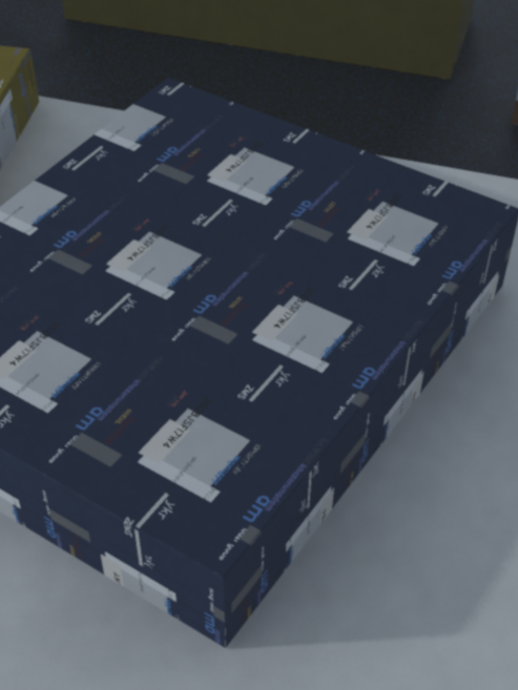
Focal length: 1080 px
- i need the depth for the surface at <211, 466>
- 44.2 cm.
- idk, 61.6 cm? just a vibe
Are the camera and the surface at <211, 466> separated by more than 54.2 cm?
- No.
